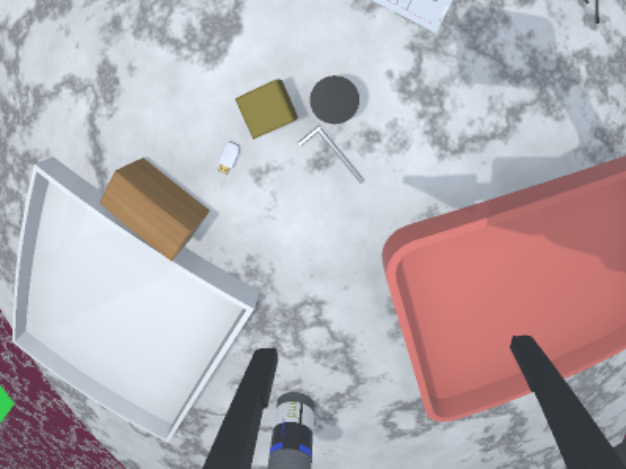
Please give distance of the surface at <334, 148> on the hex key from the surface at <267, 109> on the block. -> They're about 64 millimeters apart.
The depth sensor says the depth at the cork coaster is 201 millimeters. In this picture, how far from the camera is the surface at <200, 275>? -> 307 millimeters, roughly.
